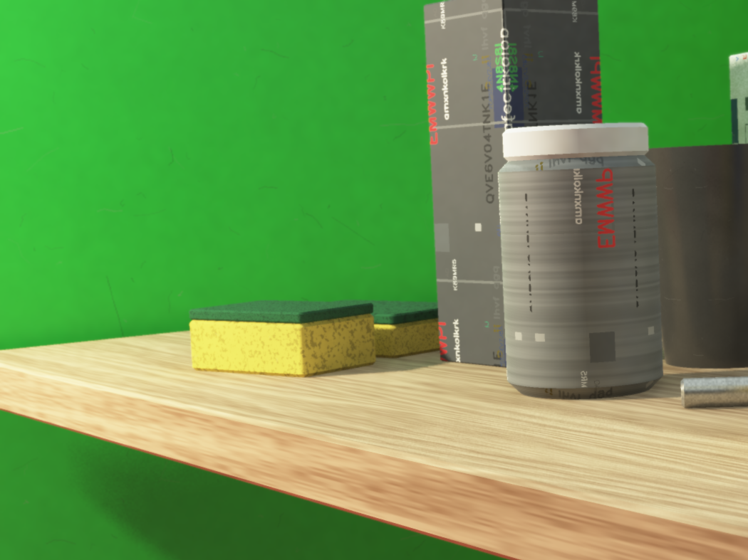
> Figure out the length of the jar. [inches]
4.9
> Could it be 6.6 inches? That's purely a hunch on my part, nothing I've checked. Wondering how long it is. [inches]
4.9
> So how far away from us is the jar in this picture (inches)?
27.3
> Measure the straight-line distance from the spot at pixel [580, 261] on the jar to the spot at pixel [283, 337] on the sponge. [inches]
8.2
